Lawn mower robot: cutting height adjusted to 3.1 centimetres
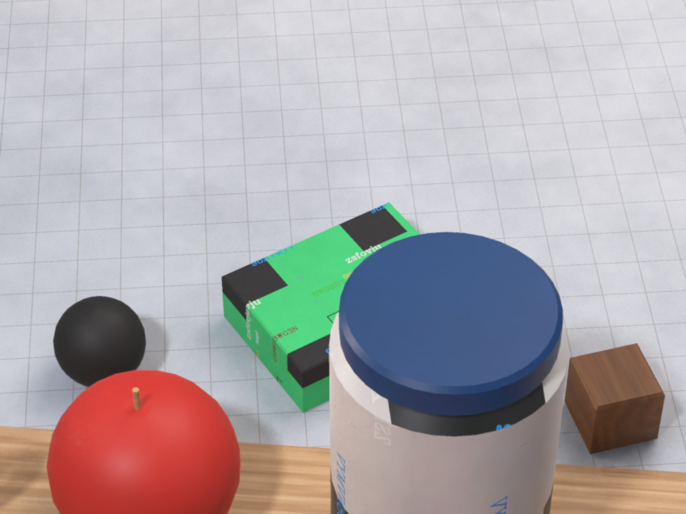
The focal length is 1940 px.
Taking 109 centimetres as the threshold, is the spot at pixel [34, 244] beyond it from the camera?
No.
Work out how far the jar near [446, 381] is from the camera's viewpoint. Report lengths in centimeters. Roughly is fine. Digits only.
66
